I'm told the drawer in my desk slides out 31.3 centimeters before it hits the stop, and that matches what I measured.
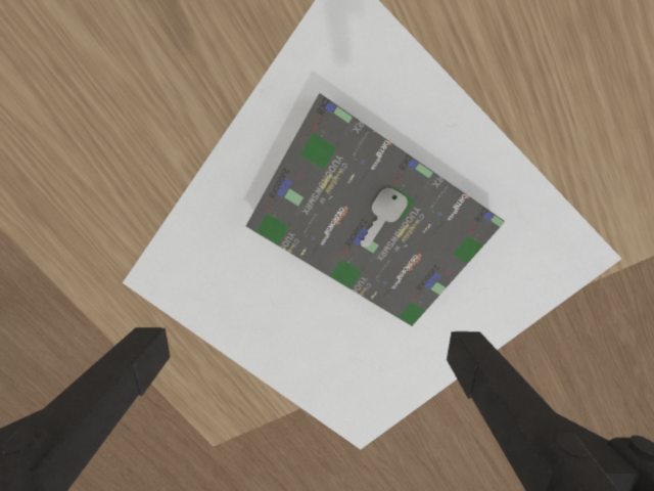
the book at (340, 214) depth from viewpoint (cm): 24.1
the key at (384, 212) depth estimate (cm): 23.5
